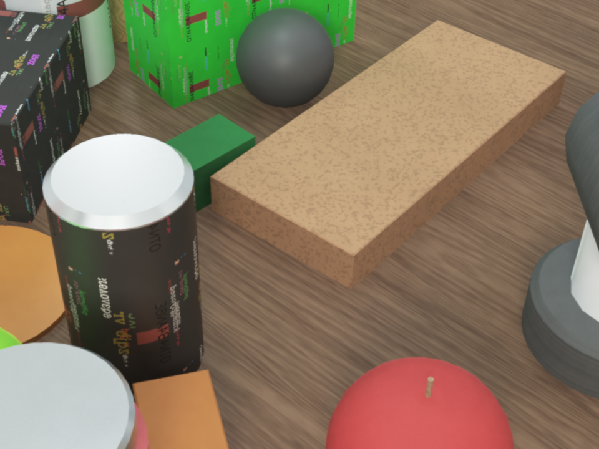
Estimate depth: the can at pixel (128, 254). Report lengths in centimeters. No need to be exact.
43 cm
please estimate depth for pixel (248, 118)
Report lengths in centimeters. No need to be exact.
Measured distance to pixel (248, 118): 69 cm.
69 cm
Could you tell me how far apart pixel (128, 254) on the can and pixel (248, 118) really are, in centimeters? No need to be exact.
27 cm
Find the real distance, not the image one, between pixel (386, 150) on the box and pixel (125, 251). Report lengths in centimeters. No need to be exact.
23 cm
